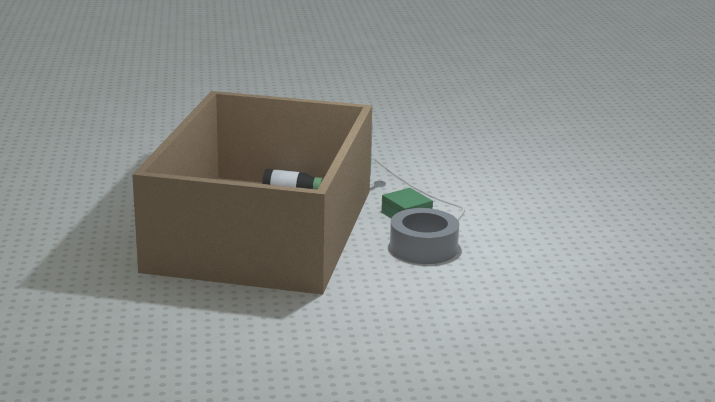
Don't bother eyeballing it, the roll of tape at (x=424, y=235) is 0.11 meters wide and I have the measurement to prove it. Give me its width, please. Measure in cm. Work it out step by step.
Physical size ≈ 11.0 cm (given)
There's nothing to calculate: the width is 11.0 cm.
